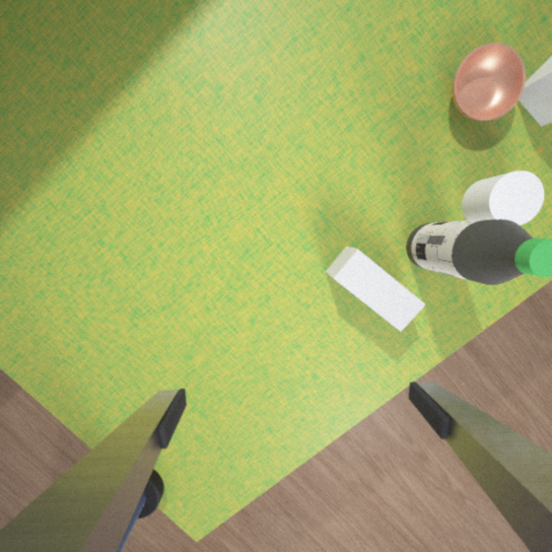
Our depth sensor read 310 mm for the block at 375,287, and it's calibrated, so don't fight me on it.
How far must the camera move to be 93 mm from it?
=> 217 mm.
